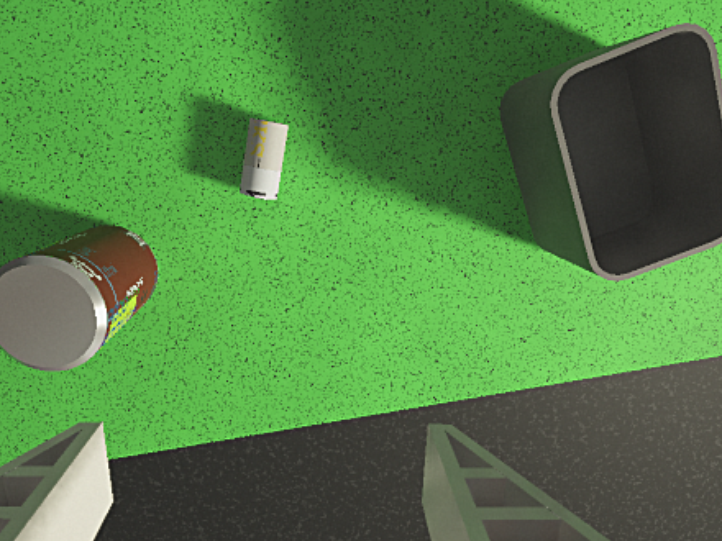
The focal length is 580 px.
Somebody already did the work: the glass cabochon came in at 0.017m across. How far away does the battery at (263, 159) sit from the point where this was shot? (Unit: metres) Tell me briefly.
Estimated at 0.386m.
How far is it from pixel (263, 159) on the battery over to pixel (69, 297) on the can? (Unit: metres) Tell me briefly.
That's roughly 0.153m.
